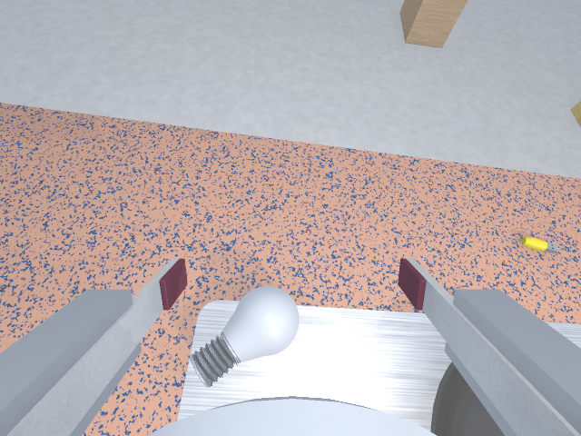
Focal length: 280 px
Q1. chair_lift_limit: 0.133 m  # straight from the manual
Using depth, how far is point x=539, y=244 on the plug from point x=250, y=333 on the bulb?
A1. 0.294 m.

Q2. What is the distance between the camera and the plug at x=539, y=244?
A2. 0.277 m.

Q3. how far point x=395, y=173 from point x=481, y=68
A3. 2.359 m.

